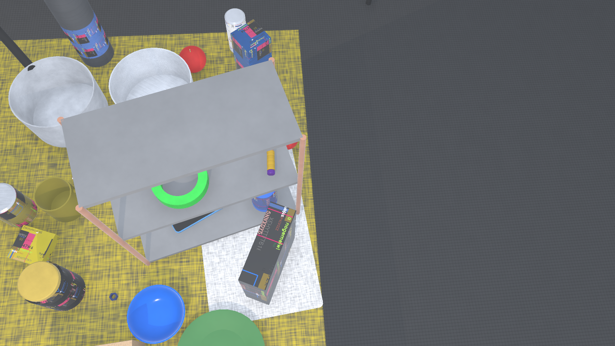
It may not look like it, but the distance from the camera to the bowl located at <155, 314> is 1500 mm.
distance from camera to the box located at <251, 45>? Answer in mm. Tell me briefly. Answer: 1591 mm from the camera.
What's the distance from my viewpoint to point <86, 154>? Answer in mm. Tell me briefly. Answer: 1086 mm.
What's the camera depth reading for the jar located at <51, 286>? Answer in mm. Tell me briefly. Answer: The depth is 1336 mm.
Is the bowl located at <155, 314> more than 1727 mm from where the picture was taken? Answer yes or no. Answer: No
